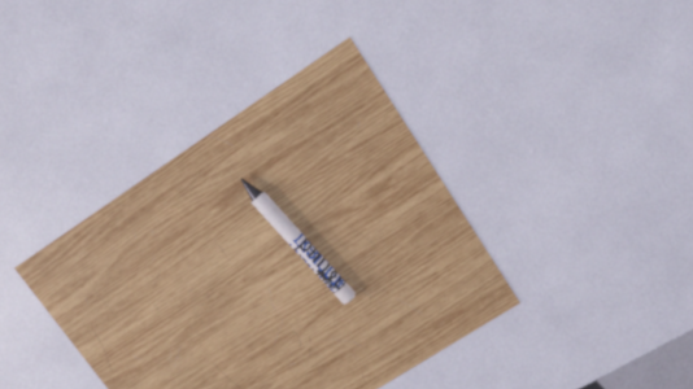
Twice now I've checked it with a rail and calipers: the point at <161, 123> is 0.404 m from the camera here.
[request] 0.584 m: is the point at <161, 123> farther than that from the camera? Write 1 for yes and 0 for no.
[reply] 0
